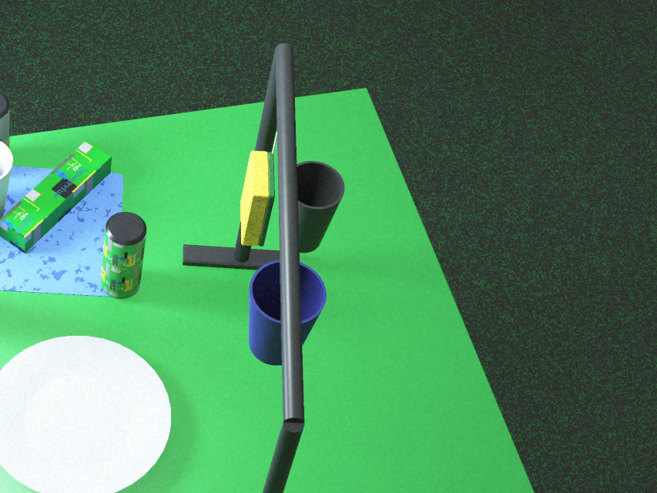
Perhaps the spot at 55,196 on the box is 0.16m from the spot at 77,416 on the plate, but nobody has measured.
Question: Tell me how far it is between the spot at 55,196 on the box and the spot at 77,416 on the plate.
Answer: About 0.32m.

